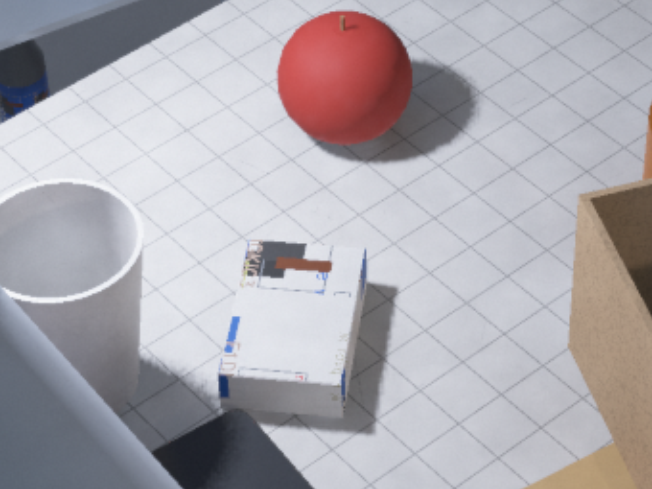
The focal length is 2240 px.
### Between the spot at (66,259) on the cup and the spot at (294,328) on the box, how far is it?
13.1 cm

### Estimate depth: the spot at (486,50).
144 cm

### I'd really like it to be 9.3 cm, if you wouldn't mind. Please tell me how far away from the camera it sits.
144 cm

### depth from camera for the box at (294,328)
124 cm

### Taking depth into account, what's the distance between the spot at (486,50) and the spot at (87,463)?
68.8 cm

